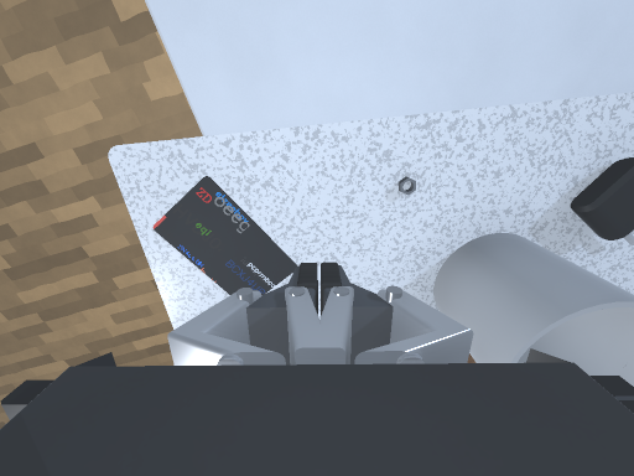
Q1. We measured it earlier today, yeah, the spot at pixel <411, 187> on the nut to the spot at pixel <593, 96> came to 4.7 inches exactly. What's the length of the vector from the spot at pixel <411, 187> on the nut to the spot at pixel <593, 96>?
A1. 4.7 inches

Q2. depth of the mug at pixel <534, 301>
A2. Around 5.4 inches

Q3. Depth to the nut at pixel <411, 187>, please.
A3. Around 7.1 inches

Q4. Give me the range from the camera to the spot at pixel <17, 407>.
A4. Around 2.2 inches

